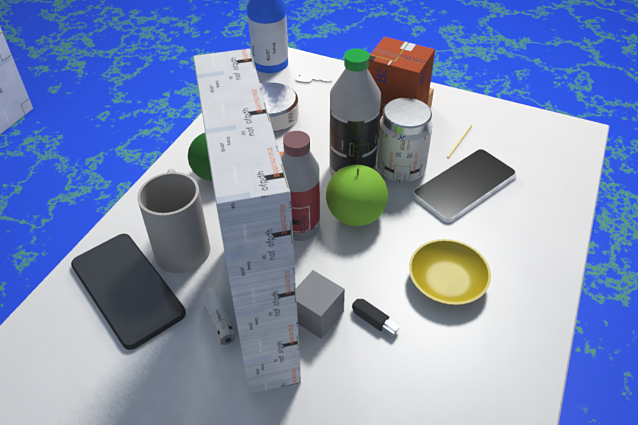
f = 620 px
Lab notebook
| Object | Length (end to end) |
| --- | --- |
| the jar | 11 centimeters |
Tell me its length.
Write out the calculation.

Real size = 11.0 cm (your figure)
Answer: 11.0 cm
